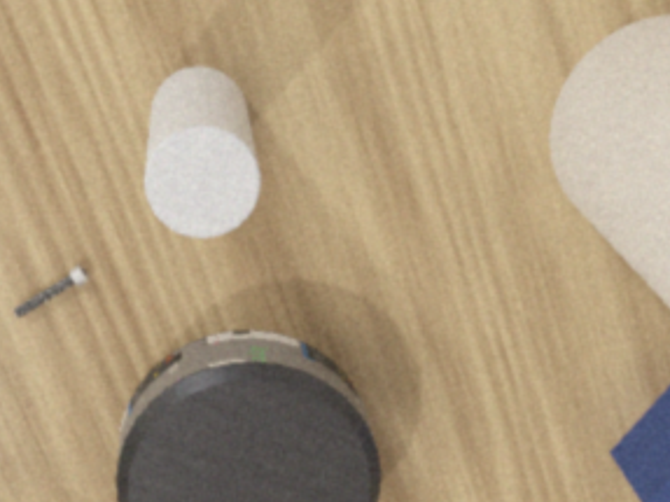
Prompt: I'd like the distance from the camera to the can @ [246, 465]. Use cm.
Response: 42 centimetres

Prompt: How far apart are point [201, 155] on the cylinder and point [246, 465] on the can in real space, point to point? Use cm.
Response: 12 centimetres

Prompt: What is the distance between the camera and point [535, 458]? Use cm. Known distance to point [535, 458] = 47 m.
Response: I think there's been a mix-up: it looks like 47 centimetres, not 47 m.

